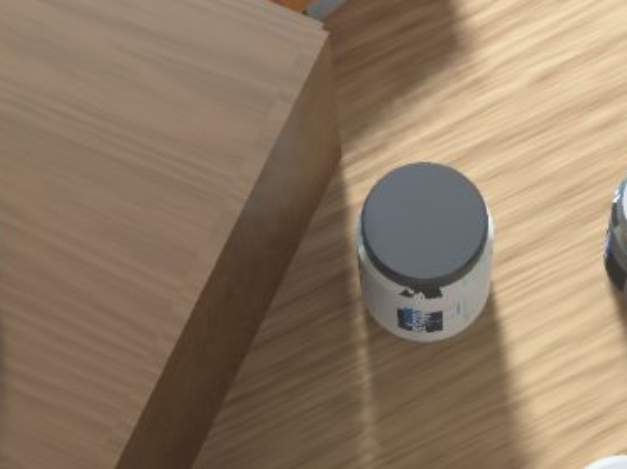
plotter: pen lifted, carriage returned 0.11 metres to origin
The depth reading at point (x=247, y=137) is 1.23 metres.
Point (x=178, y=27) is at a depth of 1.25 metres.
